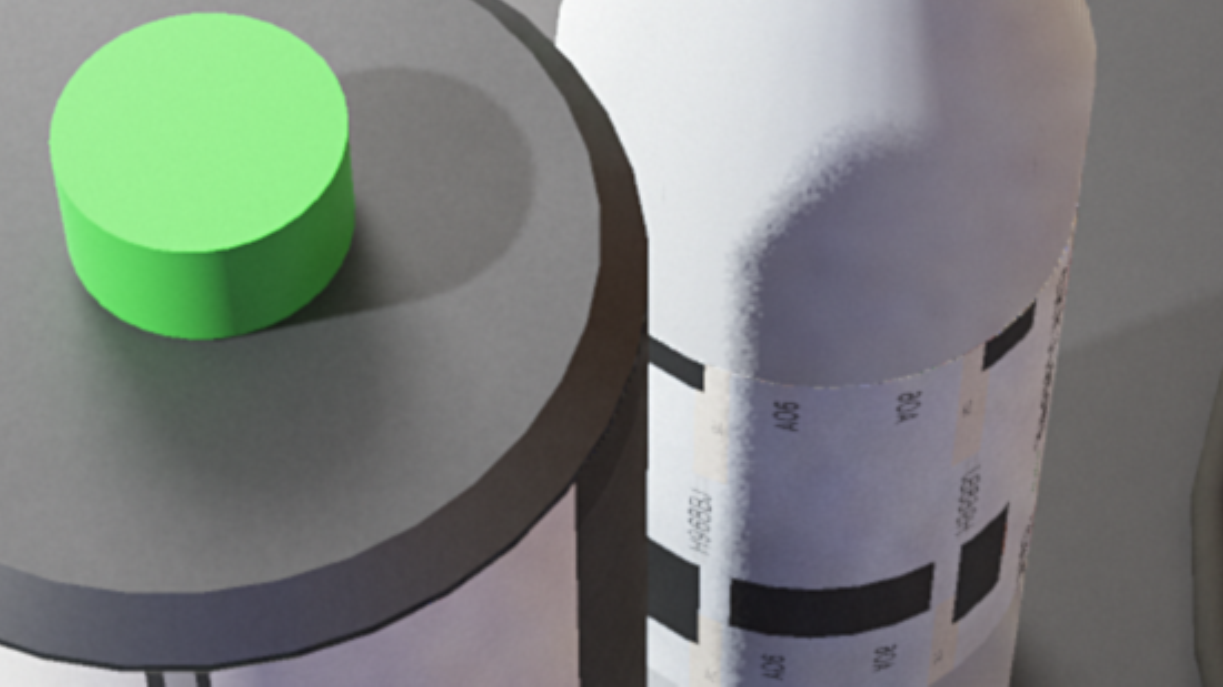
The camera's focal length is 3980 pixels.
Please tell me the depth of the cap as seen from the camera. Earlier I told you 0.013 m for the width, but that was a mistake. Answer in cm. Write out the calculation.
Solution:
True span ≈ 2.3 cm
Endpoints: (61, 200), (351, 152)
Apparent span = sqrt((351 - 61)^2 + (200 - 152)^2) = 294 px
Depth = focal length * true span / apparent span = 3980 * 2.3 / 294 = 31.1 cm
